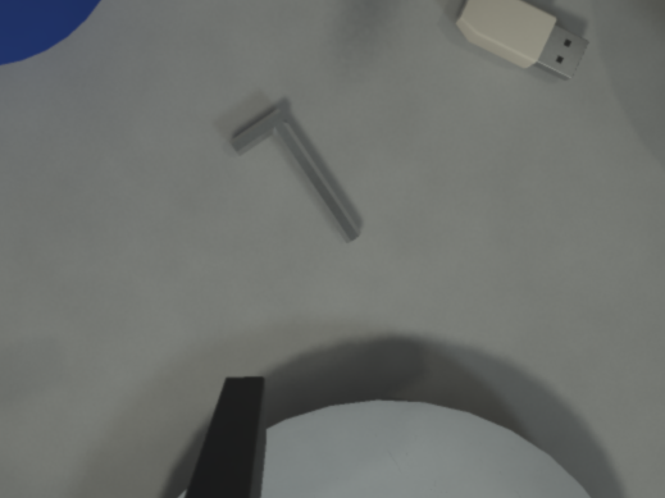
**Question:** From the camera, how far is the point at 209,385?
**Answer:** 20 centimetres

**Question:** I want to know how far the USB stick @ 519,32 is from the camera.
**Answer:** 19.1 centimetres

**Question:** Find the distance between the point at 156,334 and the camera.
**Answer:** 19.8 centimetres

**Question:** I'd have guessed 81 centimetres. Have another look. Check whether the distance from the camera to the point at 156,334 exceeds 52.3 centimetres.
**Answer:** no

